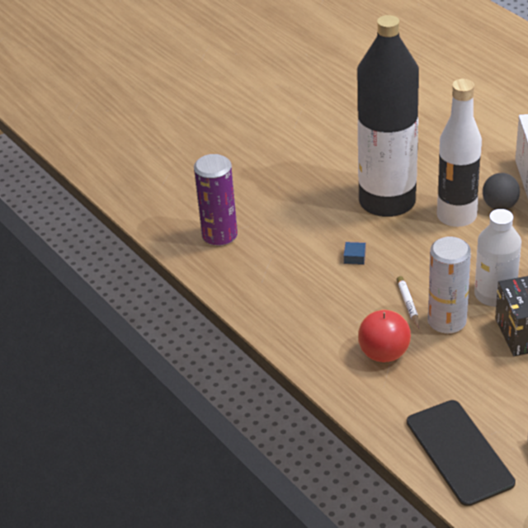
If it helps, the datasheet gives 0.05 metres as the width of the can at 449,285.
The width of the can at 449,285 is 0.05 metres.
